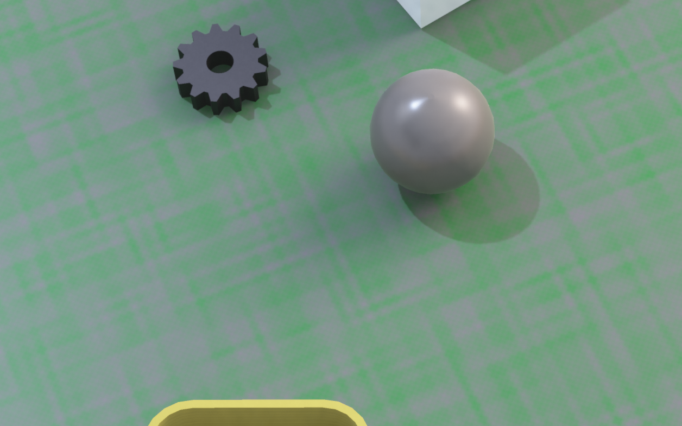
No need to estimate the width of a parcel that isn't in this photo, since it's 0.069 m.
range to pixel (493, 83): 0.756 m
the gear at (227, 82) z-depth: 0.751 m
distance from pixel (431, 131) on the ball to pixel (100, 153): 0.126 m
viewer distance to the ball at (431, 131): 0.7 m
